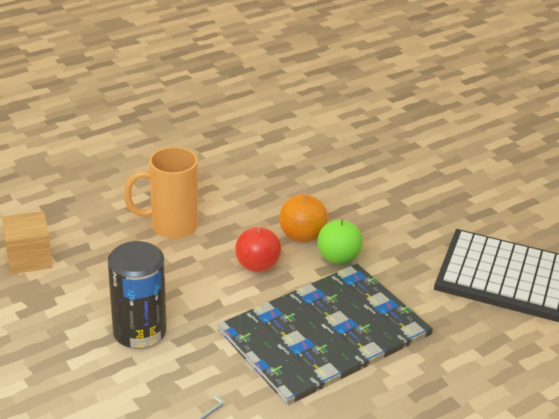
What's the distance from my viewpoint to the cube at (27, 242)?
The distance between the lens and the cube at (27, 242) is 1.37 meters.
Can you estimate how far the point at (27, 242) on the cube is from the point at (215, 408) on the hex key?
The straight-line distance between the point at (215, 408) on the hex key and the point at (27, 242) on the cube is 0.35 meters.
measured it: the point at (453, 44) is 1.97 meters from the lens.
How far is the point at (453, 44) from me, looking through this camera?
The distance between the lens and the point at (453, 44) is 1.97 meters.
